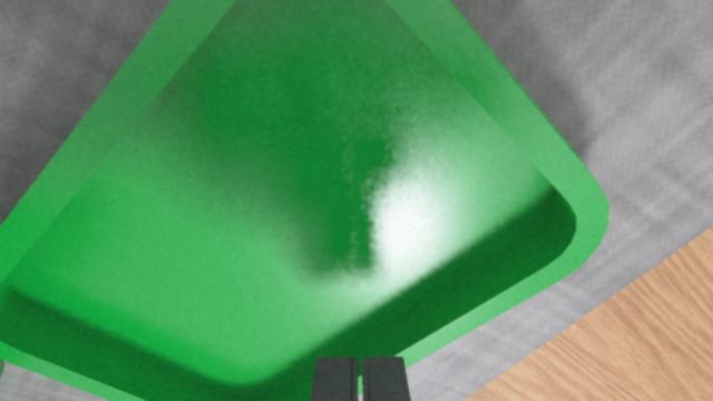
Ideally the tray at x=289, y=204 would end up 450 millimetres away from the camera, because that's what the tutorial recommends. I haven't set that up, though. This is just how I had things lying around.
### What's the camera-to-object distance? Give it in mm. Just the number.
124

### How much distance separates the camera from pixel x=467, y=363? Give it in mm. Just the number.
177

